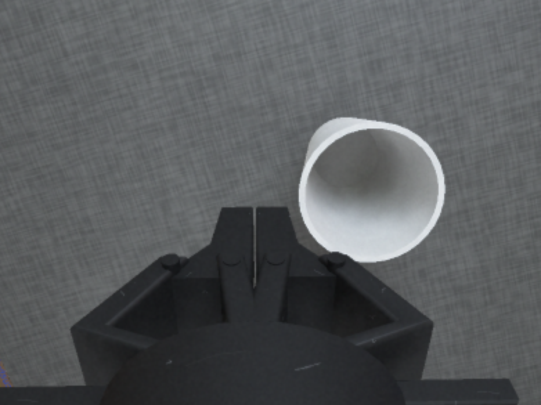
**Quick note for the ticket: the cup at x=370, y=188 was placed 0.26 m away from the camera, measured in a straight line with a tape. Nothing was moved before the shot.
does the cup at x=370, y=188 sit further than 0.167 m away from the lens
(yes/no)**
Yes.

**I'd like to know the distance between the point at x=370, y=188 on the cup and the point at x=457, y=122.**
0.058 m.

